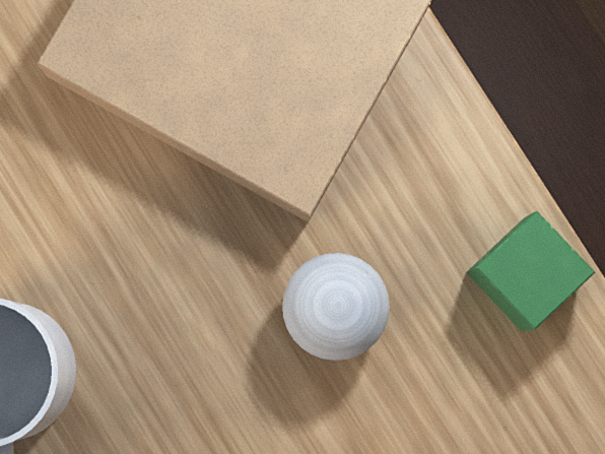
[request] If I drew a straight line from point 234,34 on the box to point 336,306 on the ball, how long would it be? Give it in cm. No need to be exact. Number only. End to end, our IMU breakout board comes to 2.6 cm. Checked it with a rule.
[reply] 16
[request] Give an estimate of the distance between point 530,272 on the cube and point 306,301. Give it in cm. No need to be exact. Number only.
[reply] 12
